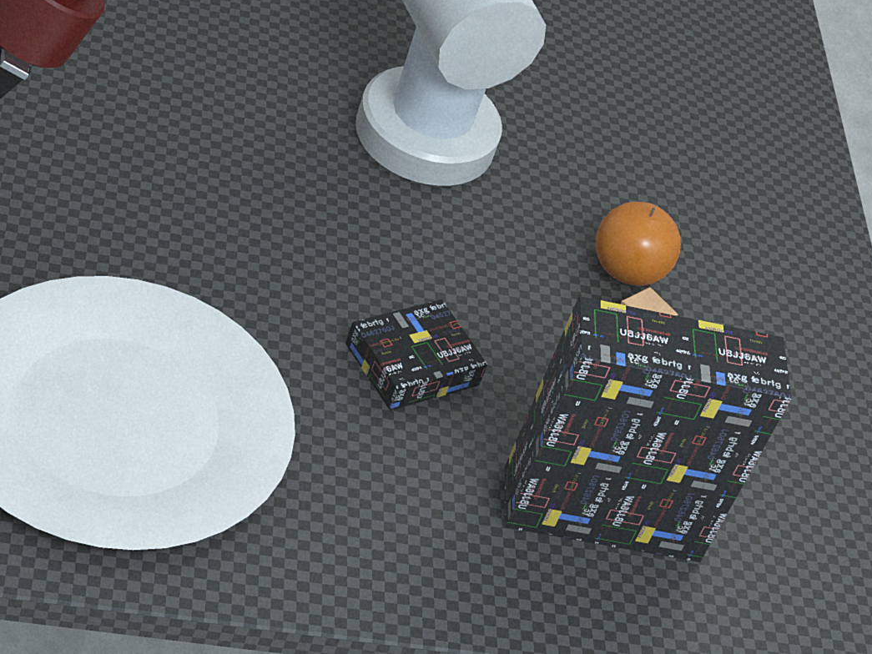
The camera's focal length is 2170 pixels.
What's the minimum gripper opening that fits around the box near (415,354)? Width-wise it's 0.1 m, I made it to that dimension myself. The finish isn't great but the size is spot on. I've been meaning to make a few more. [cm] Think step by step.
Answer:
True size ≈ 10.0 cm (your figure)
Answer: 10.0 cm
